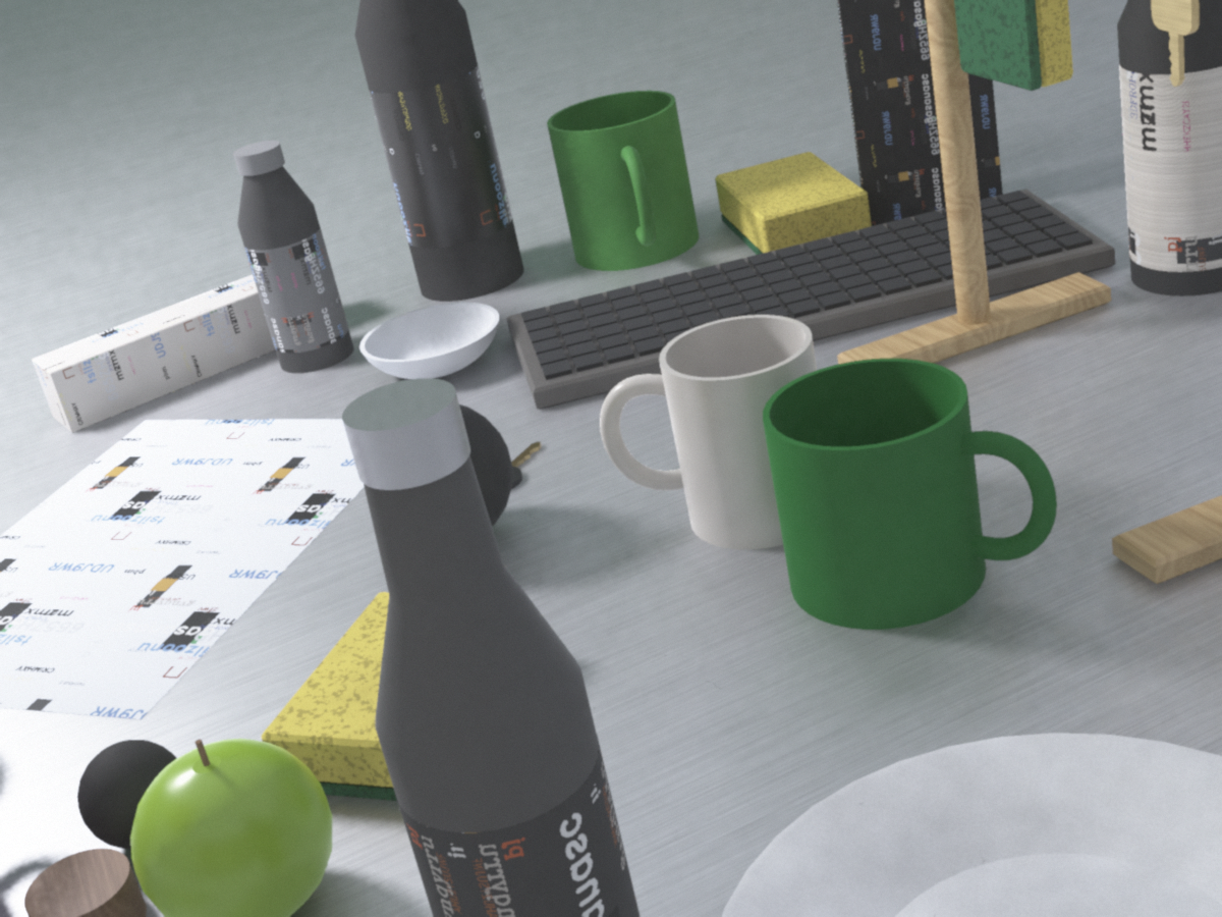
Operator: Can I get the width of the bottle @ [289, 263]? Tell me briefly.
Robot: 4.9 centimetres
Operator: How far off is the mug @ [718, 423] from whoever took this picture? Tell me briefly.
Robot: It's 76.3 centimetres away.
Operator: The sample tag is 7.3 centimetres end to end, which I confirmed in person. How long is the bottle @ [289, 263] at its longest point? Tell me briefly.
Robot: It's 15.1 centimetres long.
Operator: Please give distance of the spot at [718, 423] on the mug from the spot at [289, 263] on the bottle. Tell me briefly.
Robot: Estimated: 41.2 centimetres.
